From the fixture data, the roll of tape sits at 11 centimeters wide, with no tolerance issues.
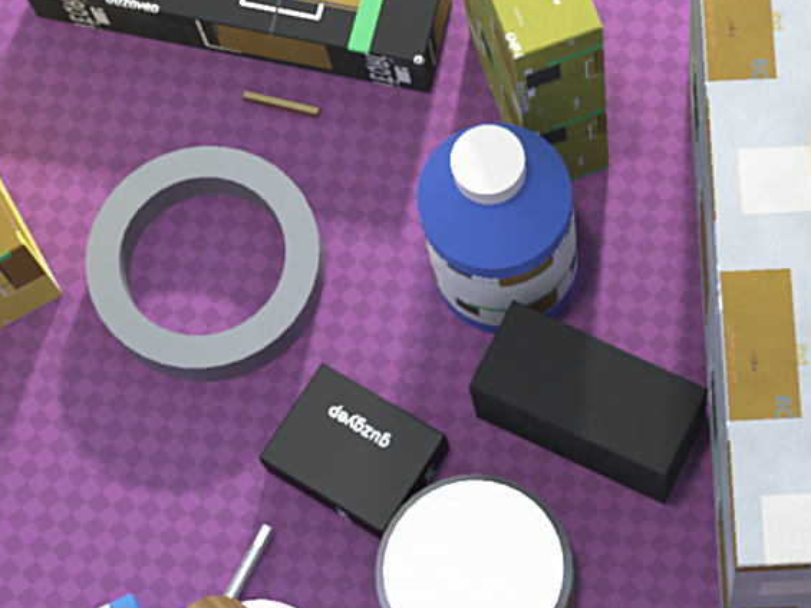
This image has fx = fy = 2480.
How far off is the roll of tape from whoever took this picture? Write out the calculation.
Real size = 11.0 cm (given)
Edges: (100, 317), (311, 211)
Apparent size = √((311 − 100)² + (317 − 211)²) = 236 px
Depth = focal length × real size / apparent size = 2480 × 11.0 / 236 = 115.6 cm
